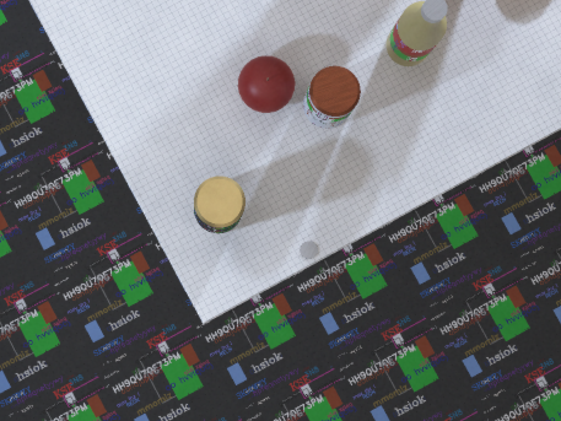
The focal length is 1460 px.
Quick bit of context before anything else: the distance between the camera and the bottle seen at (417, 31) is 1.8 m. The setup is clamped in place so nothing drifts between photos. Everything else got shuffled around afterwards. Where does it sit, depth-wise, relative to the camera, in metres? 1.8
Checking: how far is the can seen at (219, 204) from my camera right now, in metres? 1.8
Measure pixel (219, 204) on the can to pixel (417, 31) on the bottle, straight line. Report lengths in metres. 0.3
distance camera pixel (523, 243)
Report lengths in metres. 2.8
